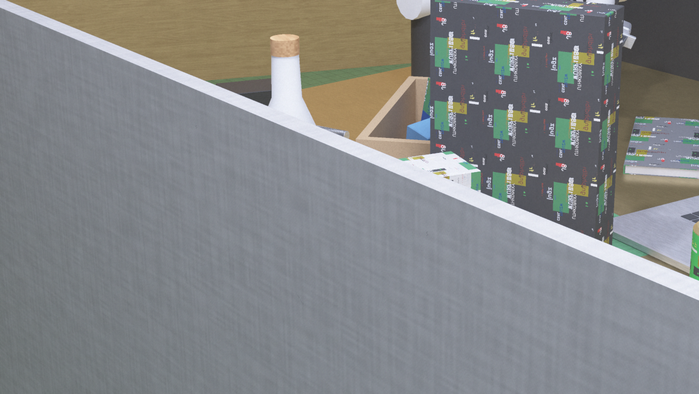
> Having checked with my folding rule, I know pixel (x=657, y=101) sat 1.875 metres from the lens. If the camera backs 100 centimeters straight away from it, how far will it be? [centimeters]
That would be 287.5 centimeters.
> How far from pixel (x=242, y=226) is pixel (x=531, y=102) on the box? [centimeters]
38.4 centimeters
